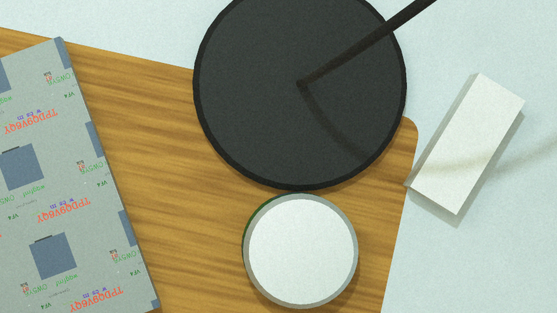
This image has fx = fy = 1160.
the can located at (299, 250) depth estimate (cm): 85
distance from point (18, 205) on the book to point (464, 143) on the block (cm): 33
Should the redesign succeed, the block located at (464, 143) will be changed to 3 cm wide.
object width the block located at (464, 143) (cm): 4
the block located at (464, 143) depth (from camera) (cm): 86
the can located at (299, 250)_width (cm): 9
